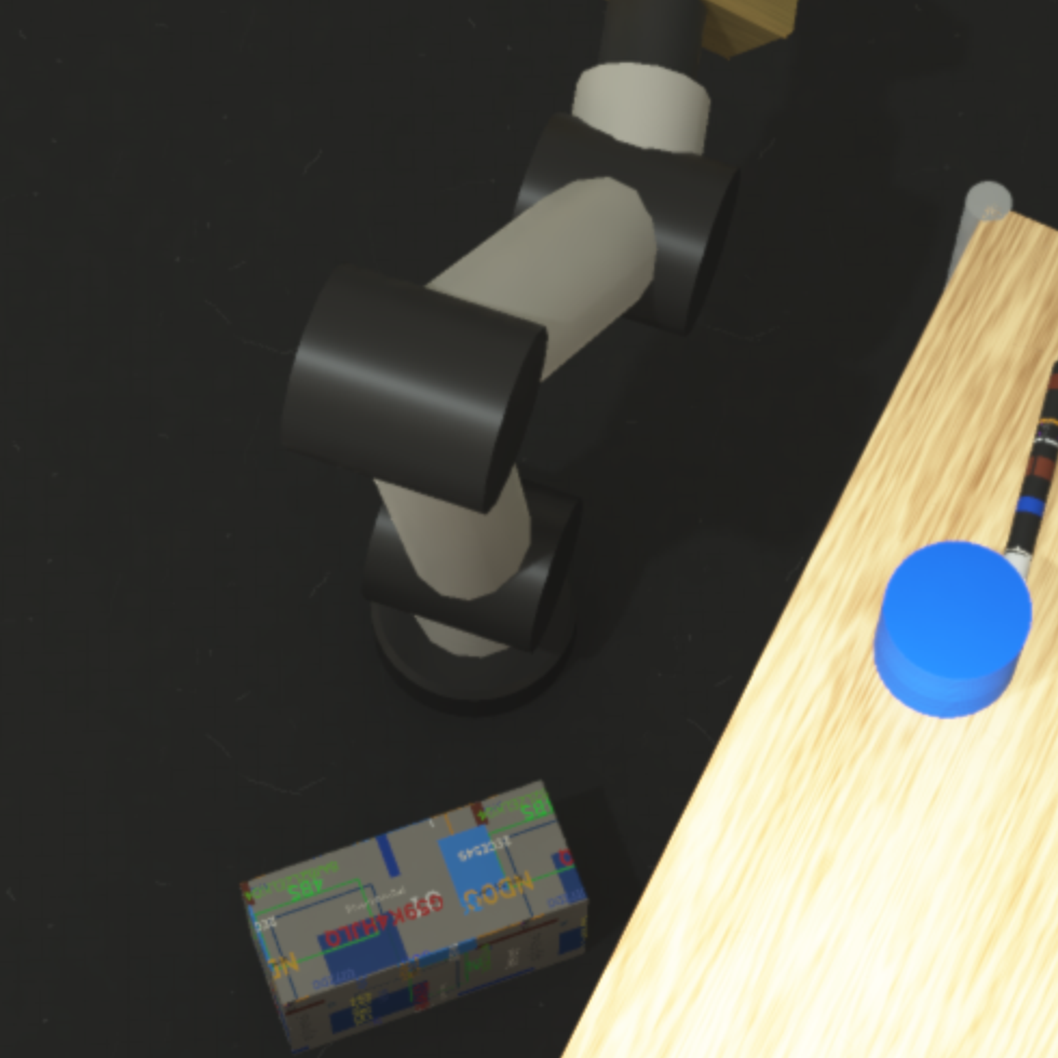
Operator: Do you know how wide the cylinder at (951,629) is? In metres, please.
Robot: 0.05 m.
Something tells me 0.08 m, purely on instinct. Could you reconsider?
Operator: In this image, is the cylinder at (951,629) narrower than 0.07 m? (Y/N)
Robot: Y.
